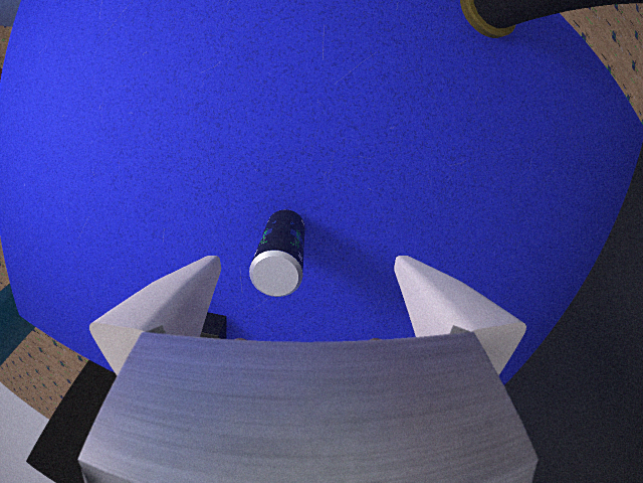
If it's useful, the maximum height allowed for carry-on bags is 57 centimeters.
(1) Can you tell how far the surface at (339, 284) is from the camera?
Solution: 43.6 centimeters
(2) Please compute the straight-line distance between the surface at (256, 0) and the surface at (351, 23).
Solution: 12.5 centimeters
